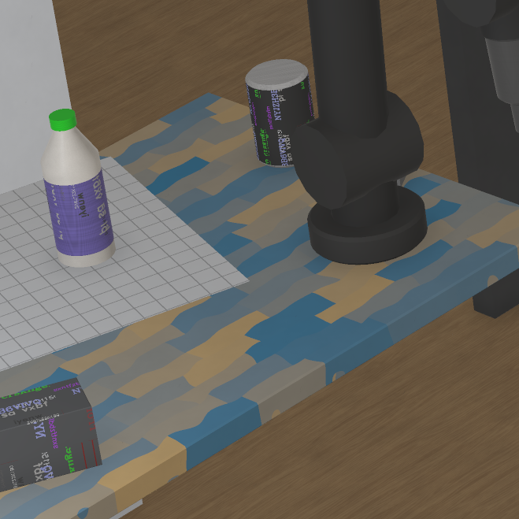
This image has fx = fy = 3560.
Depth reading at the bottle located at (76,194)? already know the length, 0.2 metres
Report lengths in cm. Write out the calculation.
Actual size = 20.0 cm (as stated)
Edge pixels: (60, 110), (89, 265)
Size in pixels = sqrt((89 - 60)**2 + (265 - 110)**2) = 158 px
Depth = focal length * actual size / size in pixels = 3560 * 20.0 / 158 = 450.6 cm
